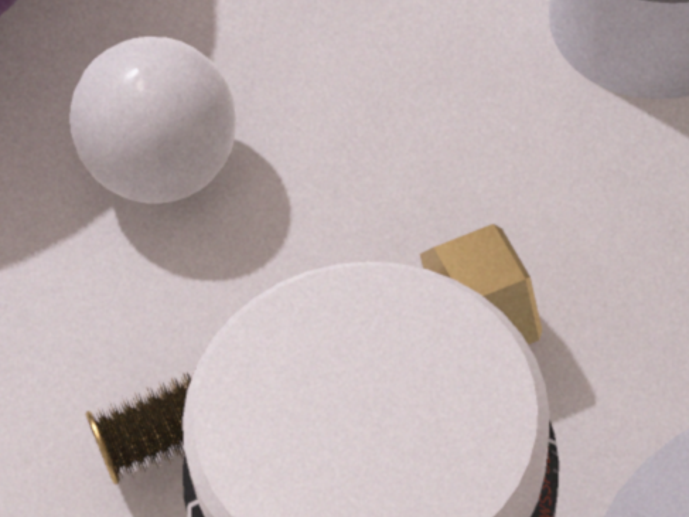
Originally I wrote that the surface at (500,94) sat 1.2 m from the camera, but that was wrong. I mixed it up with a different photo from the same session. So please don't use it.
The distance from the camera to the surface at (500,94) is 0.49 m.
